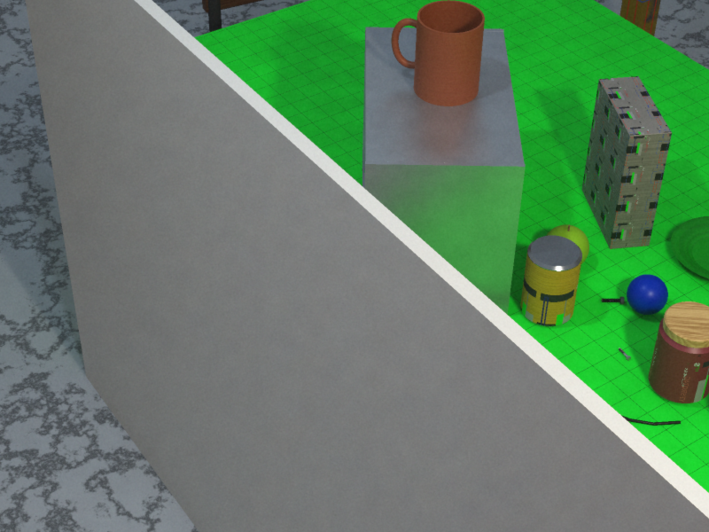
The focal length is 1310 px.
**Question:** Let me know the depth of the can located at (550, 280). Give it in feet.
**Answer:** about 5.8 feet

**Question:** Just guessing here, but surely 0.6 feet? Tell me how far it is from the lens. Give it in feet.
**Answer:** about 5.8 feet

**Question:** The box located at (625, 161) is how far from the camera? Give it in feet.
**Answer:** about 6.1 feet

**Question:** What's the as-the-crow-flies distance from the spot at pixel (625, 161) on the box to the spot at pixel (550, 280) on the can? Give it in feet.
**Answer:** about 0.7 feet

